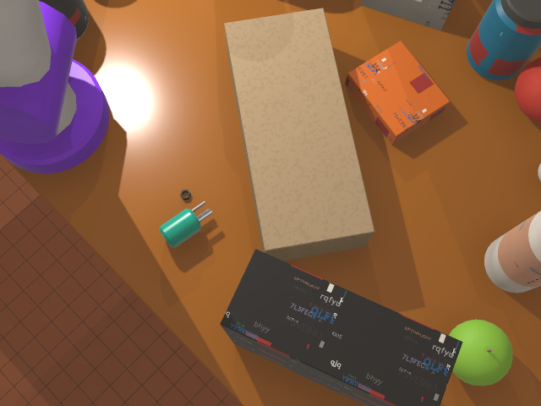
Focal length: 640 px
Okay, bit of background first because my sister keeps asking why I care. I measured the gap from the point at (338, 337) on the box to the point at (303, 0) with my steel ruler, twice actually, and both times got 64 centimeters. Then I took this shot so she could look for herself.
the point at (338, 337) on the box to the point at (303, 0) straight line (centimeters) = 64
